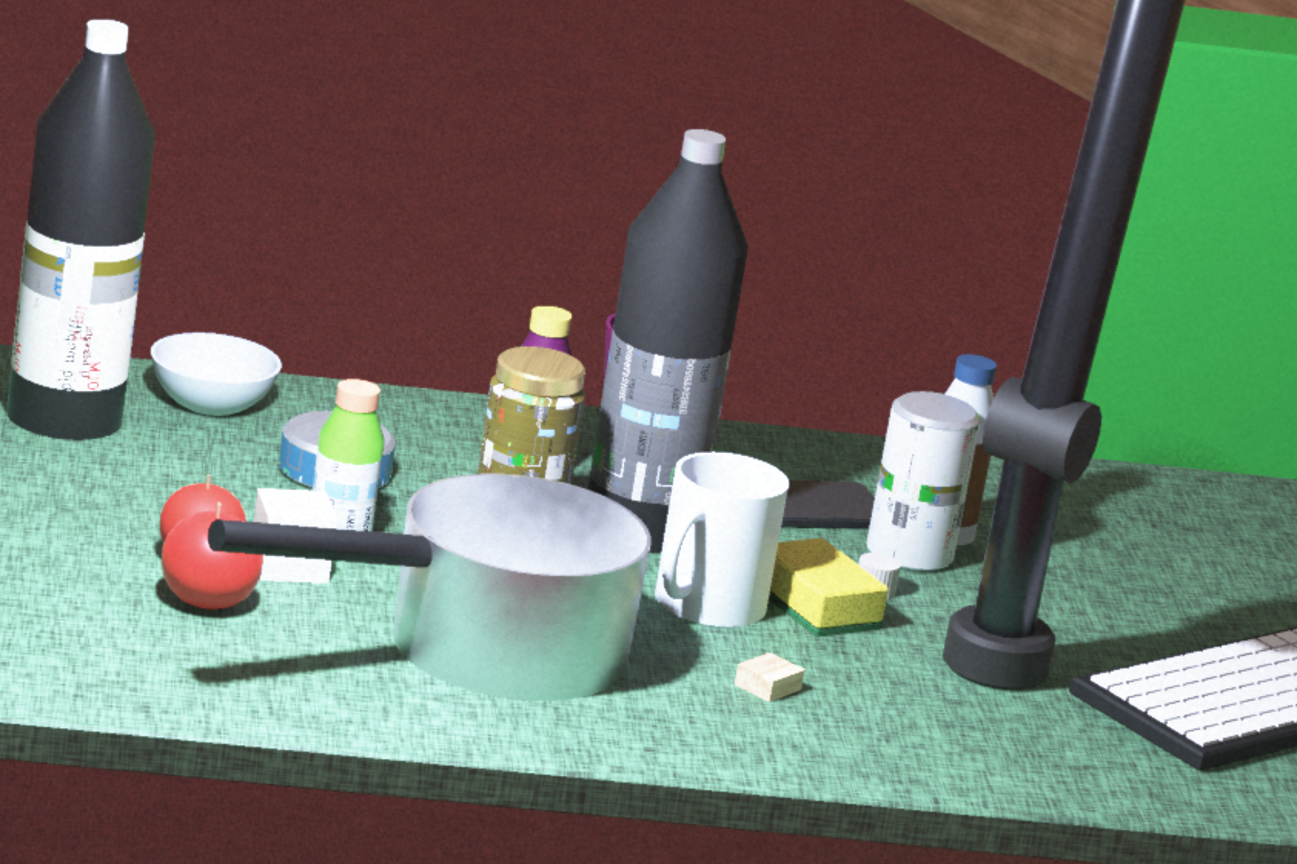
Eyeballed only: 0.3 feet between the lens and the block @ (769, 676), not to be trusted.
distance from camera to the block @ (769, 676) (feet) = 10.5
